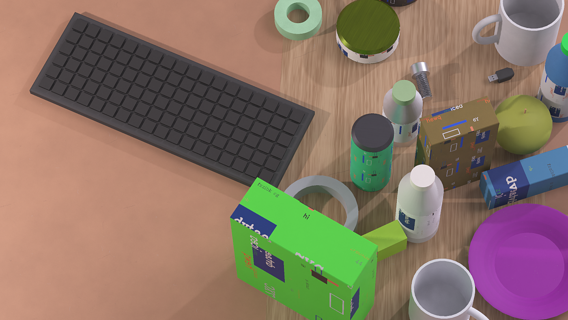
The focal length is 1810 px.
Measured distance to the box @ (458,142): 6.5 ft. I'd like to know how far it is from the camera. 6.5 ft.
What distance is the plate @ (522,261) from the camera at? 6.8 ft.
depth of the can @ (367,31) 7.1 ft.
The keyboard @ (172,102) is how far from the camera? 7 ft.
